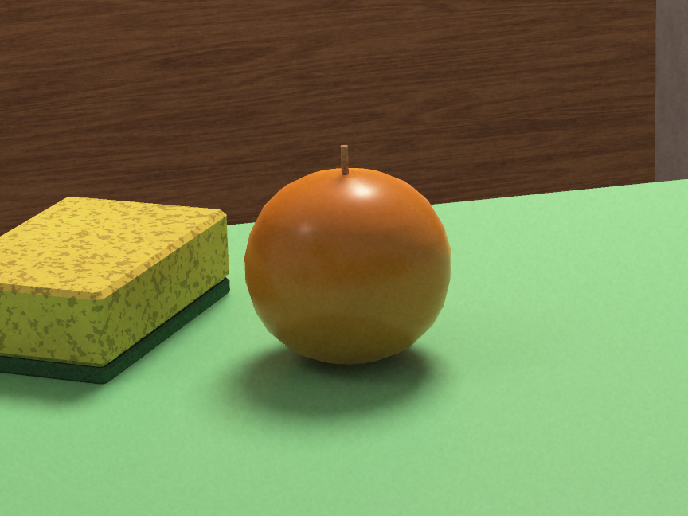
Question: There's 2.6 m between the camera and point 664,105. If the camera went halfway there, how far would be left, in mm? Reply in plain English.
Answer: It works out to 1300 millimeters.

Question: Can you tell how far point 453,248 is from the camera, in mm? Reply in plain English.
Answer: 800 millimeters from the camera.

